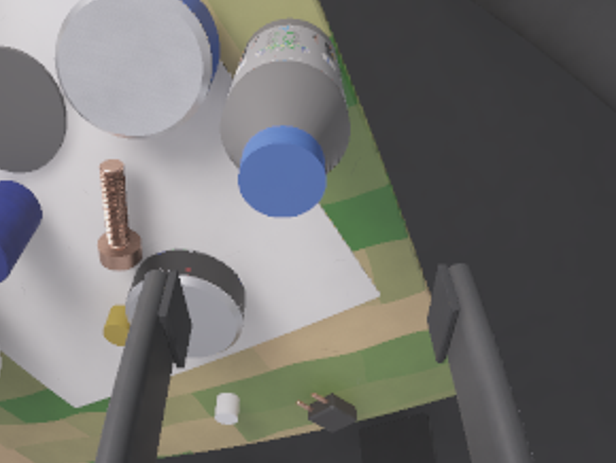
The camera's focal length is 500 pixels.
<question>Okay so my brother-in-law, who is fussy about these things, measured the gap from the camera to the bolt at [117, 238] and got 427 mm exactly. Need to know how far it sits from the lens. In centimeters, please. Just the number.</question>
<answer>42.7</answer>
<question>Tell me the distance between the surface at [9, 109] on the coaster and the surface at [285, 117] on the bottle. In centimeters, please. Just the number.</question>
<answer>28.3</answer>
